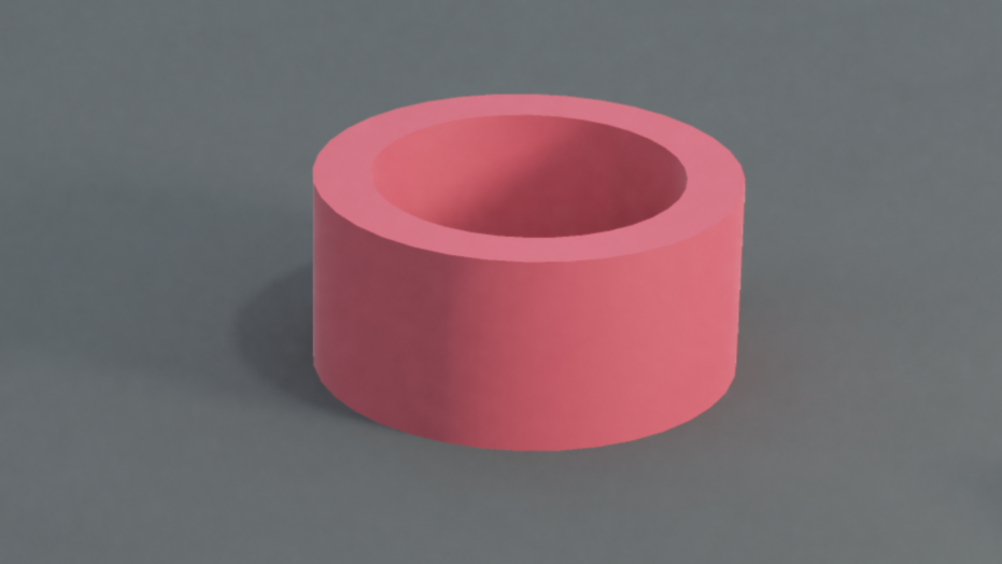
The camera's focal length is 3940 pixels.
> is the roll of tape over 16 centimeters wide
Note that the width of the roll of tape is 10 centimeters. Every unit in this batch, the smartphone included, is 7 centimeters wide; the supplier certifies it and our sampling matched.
no
